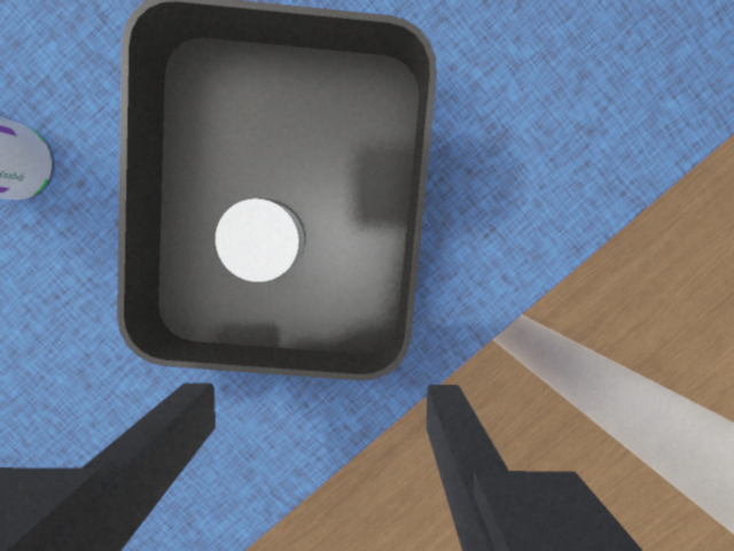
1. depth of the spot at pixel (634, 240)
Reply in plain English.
About 113.6 cm.
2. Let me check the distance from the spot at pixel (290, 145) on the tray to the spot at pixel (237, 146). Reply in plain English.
3.7 cm or so.
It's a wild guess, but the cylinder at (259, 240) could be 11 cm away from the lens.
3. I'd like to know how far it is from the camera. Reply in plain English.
Roughly 26 cm.
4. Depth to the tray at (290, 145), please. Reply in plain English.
I'd estimate 28.5 cm.
